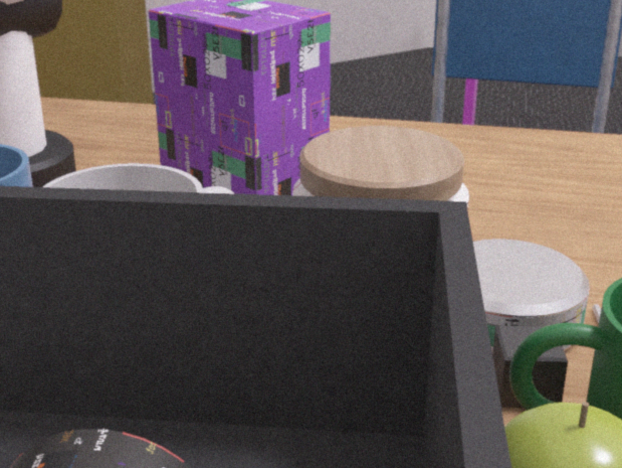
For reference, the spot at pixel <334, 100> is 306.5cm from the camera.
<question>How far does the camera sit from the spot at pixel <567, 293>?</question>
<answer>Roughly 37.5cm</answer>
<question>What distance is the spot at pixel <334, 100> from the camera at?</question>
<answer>306.5cm</answer>
